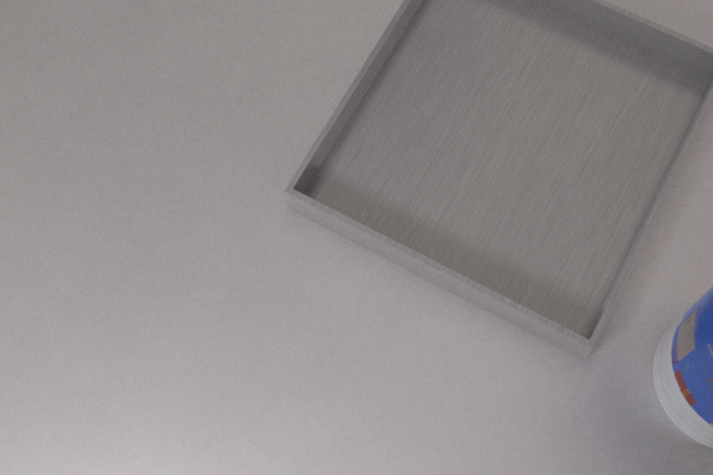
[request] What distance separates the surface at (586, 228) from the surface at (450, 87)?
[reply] 13.1 centimetres
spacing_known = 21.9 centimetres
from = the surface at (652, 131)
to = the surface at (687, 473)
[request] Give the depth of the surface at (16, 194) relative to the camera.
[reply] 64.5 centimetres
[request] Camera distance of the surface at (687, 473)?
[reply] 57.6 centimetres
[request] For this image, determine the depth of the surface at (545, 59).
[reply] 67.1 centimetres
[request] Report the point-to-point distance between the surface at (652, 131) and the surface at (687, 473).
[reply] 21.9 centimetres
